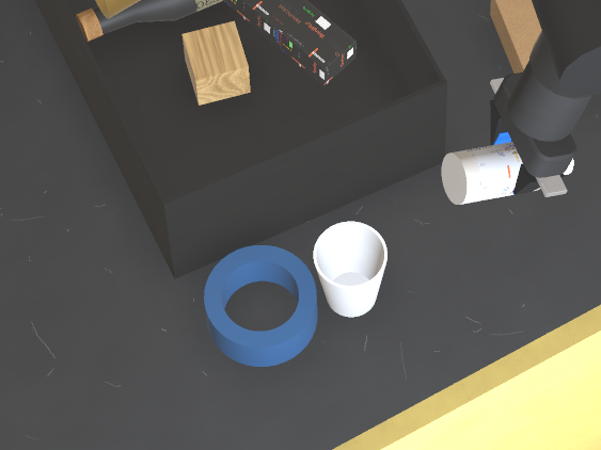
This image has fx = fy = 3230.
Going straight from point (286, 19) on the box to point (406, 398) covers 0.4 meters.
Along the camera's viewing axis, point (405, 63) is 3.23 meters out.
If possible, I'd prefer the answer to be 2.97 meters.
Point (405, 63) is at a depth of 3.23 meters.
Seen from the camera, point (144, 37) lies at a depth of 3.34 meters.
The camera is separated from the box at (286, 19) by 3.23 meters.
